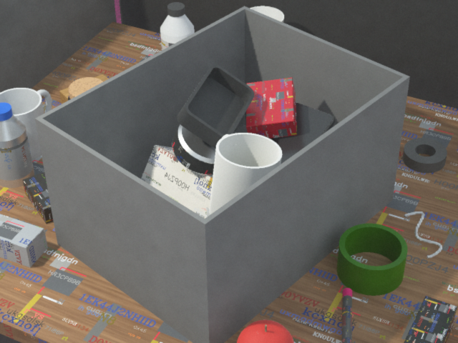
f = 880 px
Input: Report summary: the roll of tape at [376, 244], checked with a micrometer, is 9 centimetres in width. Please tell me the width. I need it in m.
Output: 0.09 m.
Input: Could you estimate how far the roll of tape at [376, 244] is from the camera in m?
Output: 1.25 m.
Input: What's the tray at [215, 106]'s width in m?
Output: 0.07 m.
